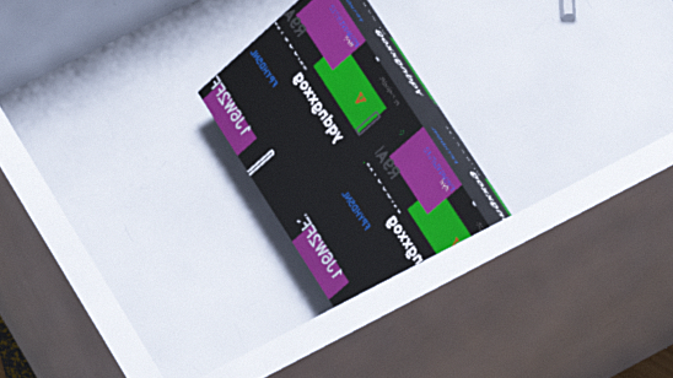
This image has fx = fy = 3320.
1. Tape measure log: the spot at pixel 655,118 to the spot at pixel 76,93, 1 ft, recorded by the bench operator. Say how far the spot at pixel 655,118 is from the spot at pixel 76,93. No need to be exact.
1 ft.
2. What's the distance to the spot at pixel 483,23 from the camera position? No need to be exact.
6 ft.
